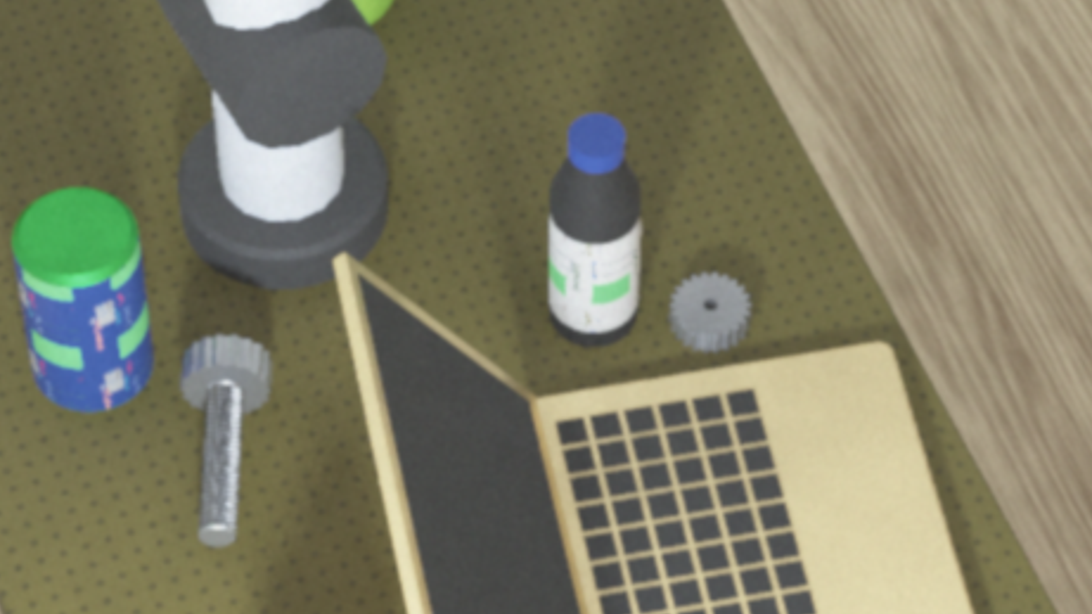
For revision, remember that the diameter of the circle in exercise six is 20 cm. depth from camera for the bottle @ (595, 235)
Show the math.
Physical size: about 4.7 cm
Opposite edges: (550, 231), (638, 231)
Apparent size = 638 - 550 = 88 px
Focal length: about 4230 px
Distance = focal length * physical size / apparent size = 4230 * 4.7 / 88 = 225.9 cm
